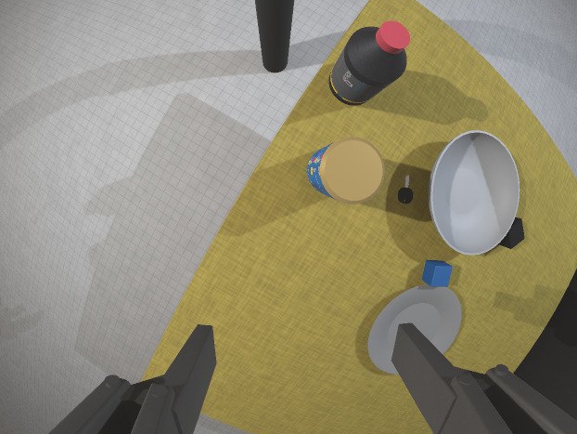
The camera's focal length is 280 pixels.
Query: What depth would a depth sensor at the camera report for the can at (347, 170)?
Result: ~26.1cm
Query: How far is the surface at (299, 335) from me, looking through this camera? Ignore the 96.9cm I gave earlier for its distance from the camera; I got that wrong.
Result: ~41.9cm
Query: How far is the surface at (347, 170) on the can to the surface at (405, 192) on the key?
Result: ~17.2cm
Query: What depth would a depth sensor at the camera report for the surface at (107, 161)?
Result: ~93.6cm
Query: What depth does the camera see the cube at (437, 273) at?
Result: ~37.8cm
